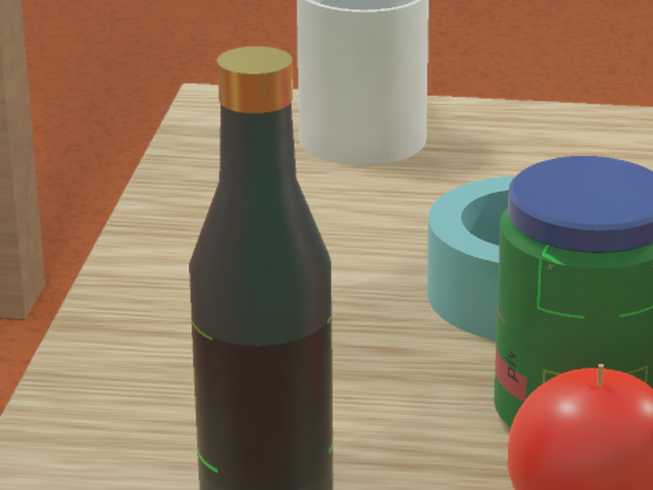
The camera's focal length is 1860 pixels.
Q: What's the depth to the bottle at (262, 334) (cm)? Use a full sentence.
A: Measured from the camera, the bottle at (262, 334) is 78.2 cm away.
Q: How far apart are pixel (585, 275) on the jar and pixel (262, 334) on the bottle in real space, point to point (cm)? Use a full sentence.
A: A straight line from pixel (585, 275) on the jar to pixel (262, 334) on the bottle would be 16.8 cm long.
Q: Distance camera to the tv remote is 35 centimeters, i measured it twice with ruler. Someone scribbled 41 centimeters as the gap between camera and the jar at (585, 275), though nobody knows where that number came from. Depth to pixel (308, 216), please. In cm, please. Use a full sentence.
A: In camera coordinates, pixel (308, 216) has a depth of 78.5 cm.
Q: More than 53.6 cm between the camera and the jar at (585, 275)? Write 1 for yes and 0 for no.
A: 1
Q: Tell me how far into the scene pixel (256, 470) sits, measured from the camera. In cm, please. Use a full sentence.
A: The depth of pixel (256, 470) is 81.3 cm.
